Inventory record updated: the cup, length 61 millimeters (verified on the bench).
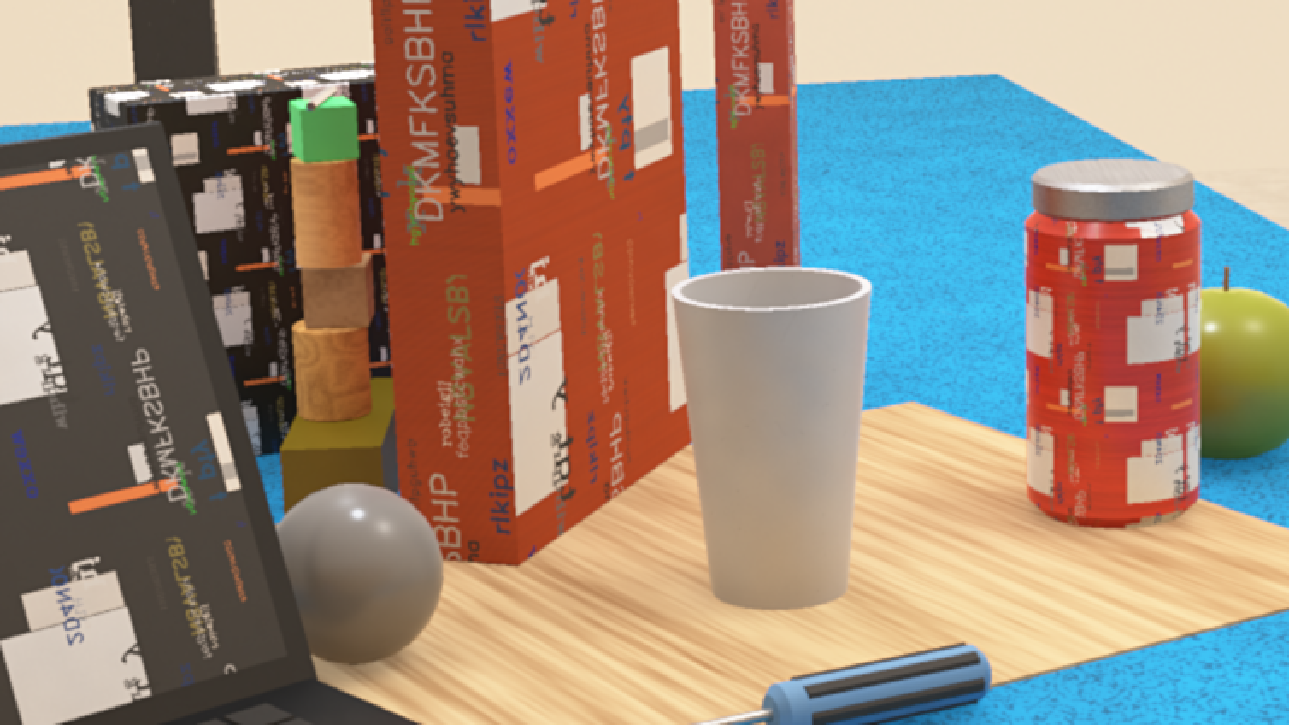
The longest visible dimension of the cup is 61 millimeters.
